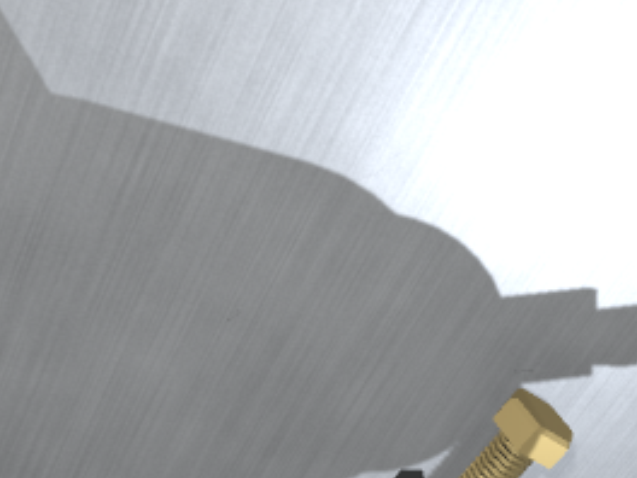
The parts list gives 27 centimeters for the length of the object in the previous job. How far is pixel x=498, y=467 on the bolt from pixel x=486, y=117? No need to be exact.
About 8 centimeters

